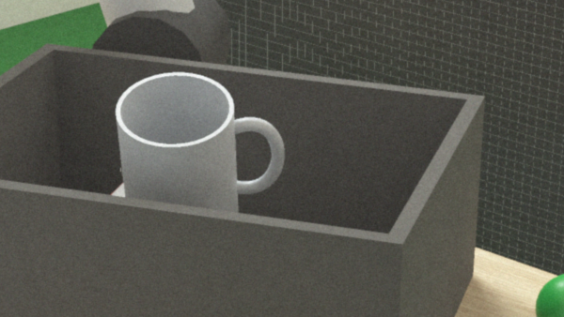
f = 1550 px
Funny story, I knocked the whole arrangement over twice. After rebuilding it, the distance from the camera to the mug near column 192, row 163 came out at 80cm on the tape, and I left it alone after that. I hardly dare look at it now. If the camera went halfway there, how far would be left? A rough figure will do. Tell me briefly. That comes to 40cm.
